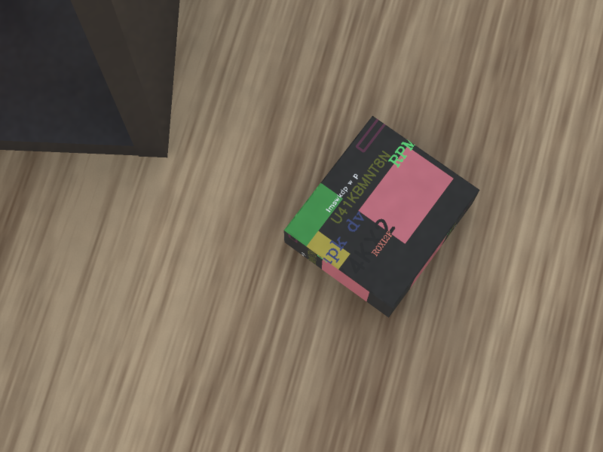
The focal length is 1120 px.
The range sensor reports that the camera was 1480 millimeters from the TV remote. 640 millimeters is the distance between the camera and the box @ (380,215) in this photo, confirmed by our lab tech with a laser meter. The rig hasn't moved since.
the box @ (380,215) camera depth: 640 millimeters
